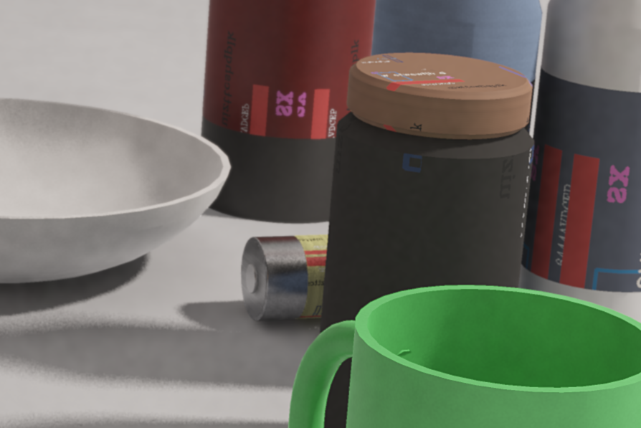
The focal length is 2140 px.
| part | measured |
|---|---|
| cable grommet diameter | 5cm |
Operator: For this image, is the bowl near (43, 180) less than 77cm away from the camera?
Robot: no
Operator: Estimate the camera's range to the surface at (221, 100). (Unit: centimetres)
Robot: 97cm
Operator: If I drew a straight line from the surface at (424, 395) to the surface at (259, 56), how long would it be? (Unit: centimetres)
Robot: 46cm
